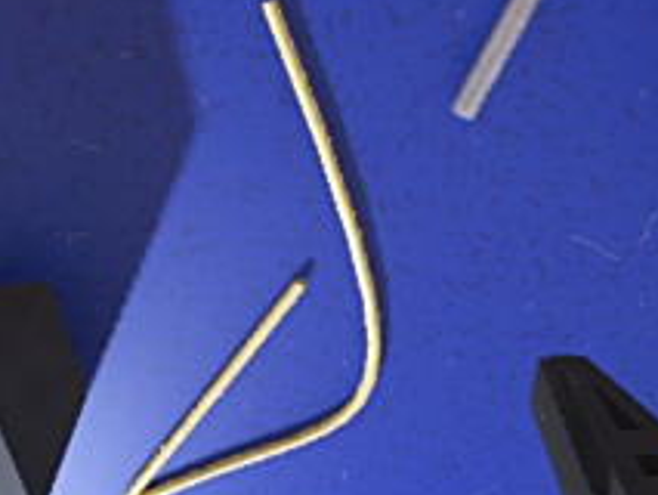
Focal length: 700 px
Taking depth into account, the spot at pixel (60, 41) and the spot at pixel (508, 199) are 0.12 meters apart.
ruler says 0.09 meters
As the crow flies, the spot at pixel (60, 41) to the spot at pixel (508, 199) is 0.09 meters.
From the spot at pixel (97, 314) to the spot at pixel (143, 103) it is 0.05 meters.
